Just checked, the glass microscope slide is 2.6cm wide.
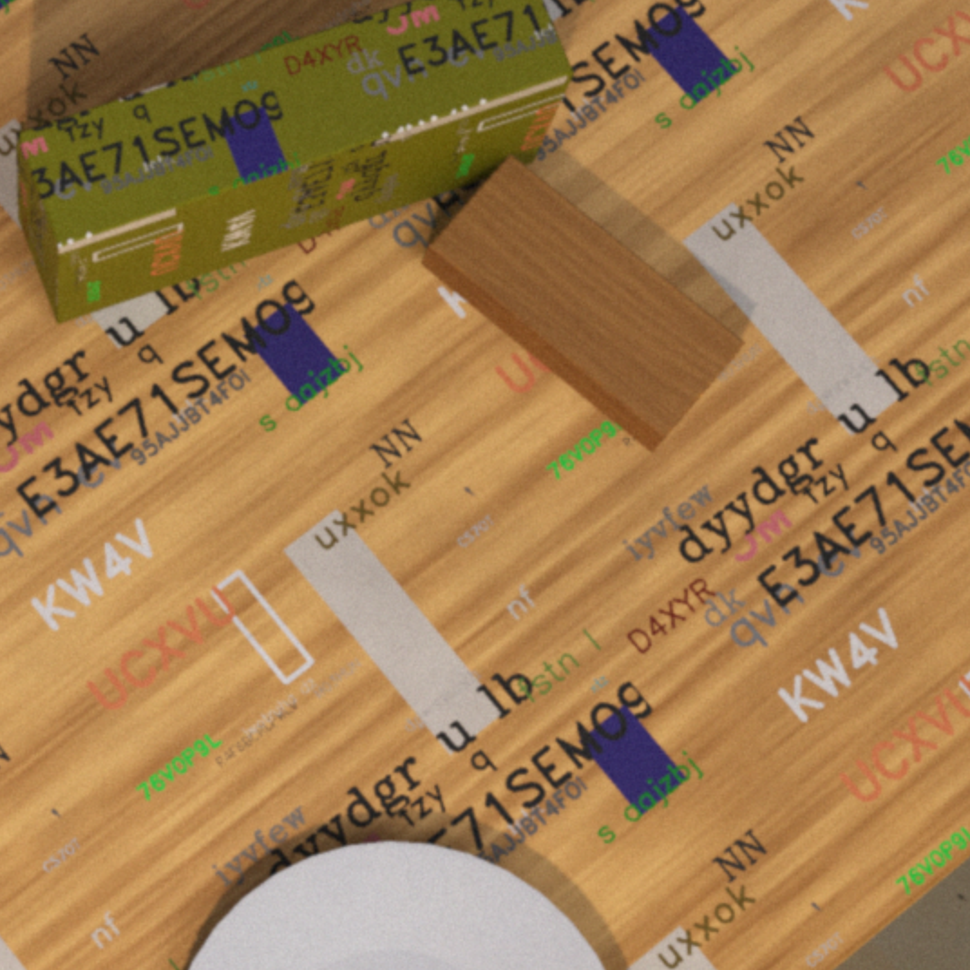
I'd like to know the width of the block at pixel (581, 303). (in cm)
That'd be about 4.7cm.
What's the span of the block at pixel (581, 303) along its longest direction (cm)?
Looks like 9.8cm.
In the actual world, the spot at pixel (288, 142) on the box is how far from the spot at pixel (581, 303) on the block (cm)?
The distance is about 12.3cm.
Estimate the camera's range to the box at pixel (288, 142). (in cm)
Roughly 98cm from the viewpoint.
